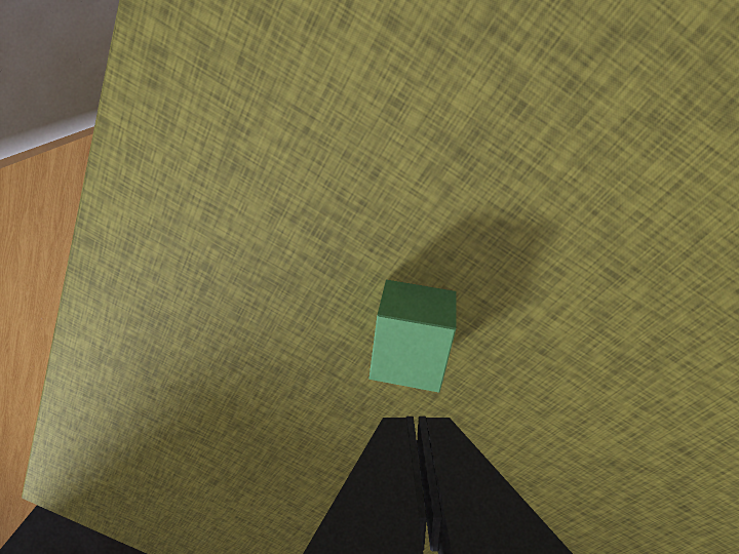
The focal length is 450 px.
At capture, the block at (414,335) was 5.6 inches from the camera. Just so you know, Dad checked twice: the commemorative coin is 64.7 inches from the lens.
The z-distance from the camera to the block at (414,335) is 5.6 inches.
